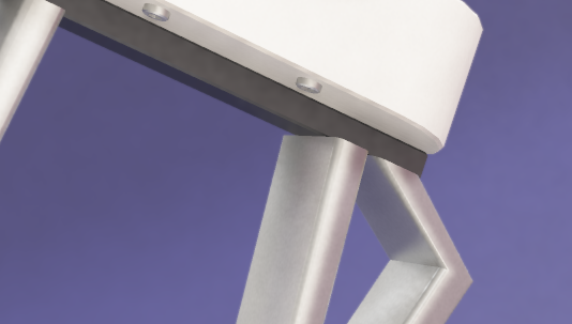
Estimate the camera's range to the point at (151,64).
About 314 millimetres
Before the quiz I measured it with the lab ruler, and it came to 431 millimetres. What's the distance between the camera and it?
431 millimetres
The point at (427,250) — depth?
About 461 millimetres
